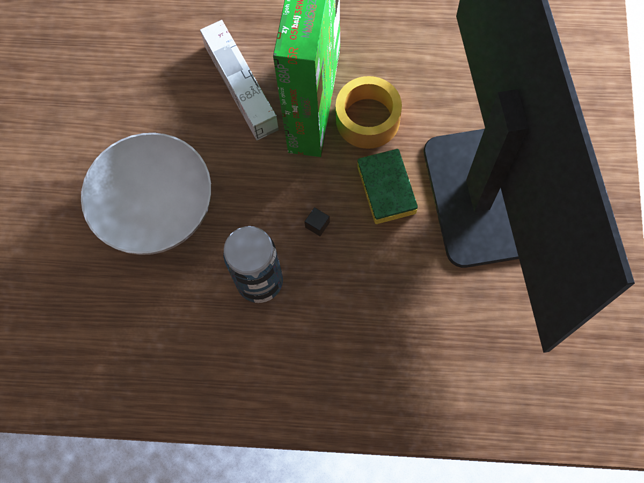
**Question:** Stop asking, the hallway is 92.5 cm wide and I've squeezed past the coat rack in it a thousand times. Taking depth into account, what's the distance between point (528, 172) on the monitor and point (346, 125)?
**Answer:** Around 33.3 cm, point to point.

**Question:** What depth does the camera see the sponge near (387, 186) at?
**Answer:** Around 121.4 cm.

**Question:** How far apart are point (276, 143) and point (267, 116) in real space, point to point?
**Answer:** Just about 5.5 cm.

